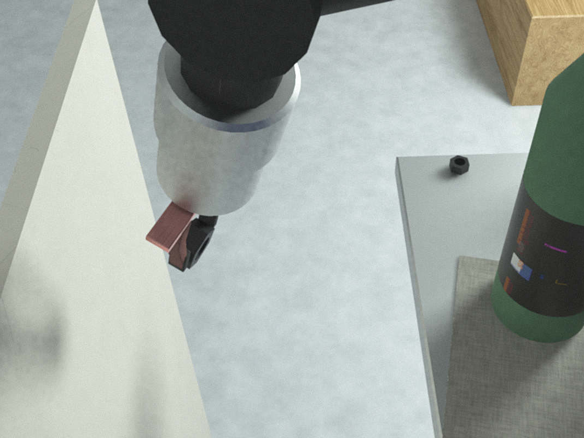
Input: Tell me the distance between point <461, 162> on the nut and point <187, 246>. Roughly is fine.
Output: 38 cm.
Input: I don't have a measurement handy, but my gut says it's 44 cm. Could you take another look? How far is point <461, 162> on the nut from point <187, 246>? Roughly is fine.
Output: 38 cm.
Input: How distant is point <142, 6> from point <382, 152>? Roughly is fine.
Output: 117 cm.
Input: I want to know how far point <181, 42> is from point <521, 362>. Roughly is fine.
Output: 45 cm.
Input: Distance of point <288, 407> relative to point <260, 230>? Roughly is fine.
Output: 52 cm.
